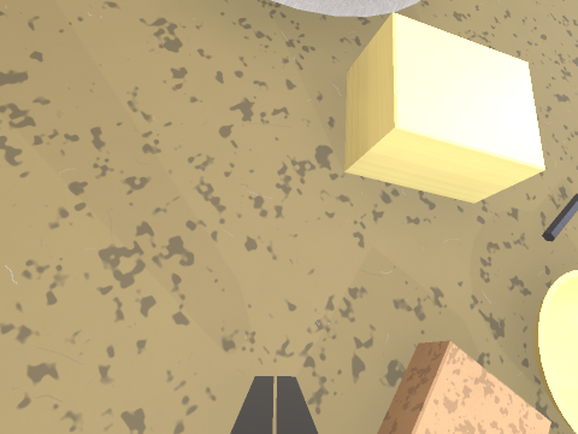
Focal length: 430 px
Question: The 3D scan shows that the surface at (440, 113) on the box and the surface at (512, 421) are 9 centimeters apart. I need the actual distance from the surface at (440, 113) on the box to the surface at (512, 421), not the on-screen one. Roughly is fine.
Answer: 9 centimeters

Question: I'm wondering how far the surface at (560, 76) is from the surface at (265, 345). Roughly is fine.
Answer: 20 centimeters

